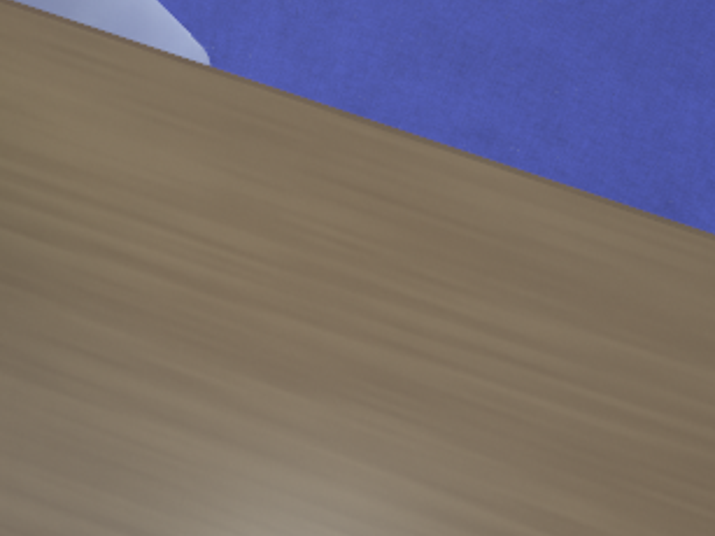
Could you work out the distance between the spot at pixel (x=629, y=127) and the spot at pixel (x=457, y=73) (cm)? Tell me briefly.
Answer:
Around 19.2 cm, point to point.
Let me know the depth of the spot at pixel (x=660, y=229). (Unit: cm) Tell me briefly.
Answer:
Maybe 32.5 cm.
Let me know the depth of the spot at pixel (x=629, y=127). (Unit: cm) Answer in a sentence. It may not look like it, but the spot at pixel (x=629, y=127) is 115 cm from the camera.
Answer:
The camera is 115 cm from the spot at pixel (x=629, y=127).
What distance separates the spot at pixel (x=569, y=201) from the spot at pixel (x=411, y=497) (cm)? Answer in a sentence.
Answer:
I get 10.6 cm.
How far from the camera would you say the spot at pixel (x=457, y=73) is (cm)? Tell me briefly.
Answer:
Depth: 114.3 cm.
